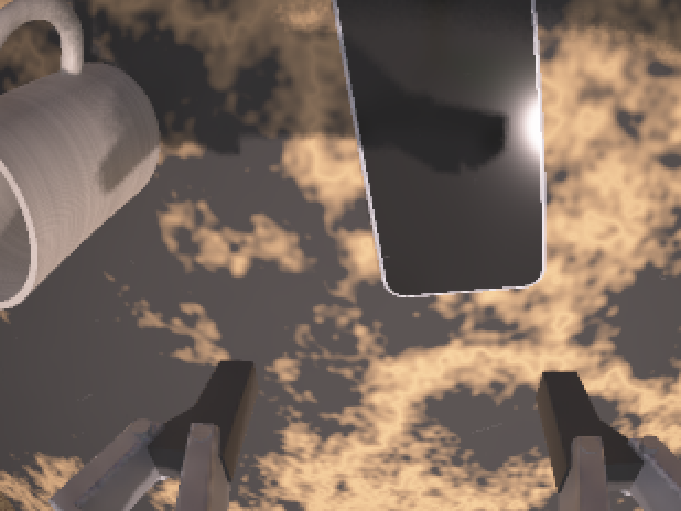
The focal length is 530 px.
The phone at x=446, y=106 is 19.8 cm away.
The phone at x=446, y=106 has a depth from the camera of 19.8 cm.
